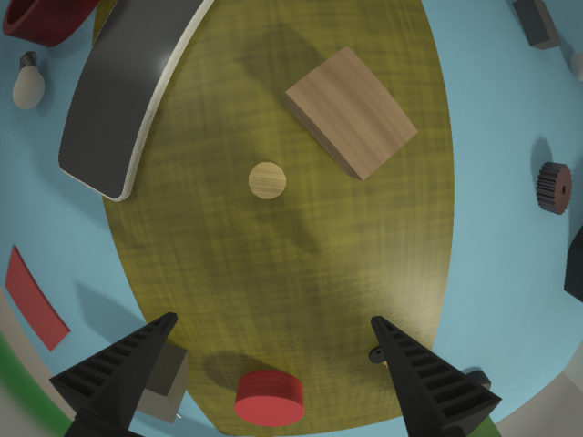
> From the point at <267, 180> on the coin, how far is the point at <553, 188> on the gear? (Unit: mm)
212 mm
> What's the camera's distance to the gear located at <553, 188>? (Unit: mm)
102 mm
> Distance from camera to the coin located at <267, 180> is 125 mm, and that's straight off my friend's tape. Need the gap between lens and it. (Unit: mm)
125 mm
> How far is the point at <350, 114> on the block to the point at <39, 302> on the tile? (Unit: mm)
344 mm
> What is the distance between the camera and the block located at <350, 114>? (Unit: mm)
91 mm
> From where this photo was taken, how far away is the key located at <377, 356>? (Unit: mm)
159 mm
